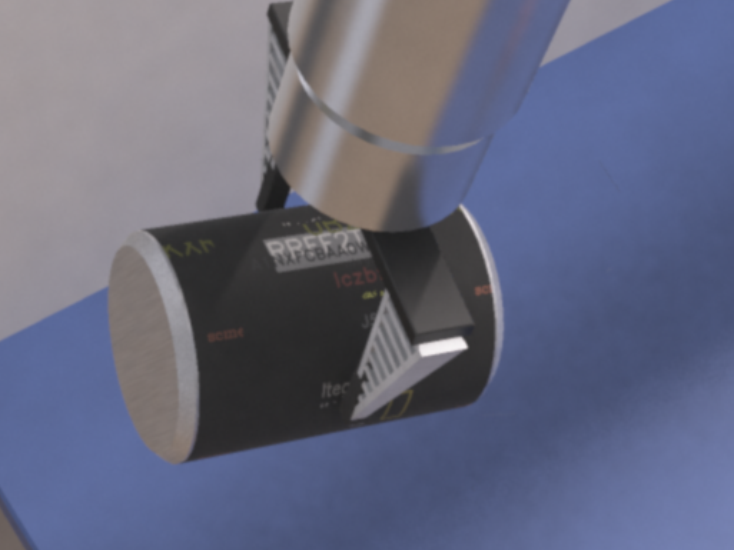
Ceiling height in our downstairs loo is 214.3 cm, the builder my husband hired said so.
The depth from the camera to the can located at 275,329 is 62.3 cm.
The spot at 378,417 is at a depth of 65.9 cm.
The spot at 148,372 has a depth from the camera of 64.3 cm.
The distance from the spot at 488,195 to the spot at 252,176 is 12.4 cm.
